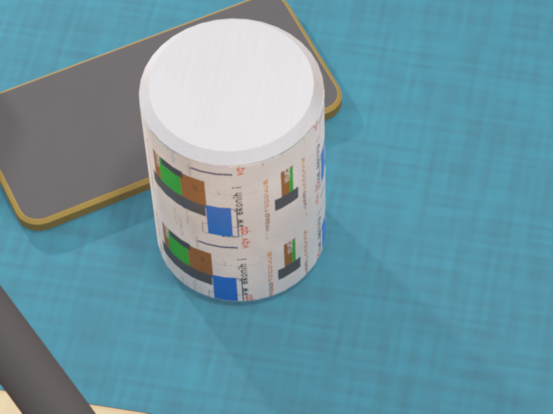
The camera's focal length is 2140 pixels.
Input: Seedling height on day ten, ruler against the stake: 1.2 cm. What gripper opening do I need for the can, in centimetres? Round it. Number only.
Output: 7
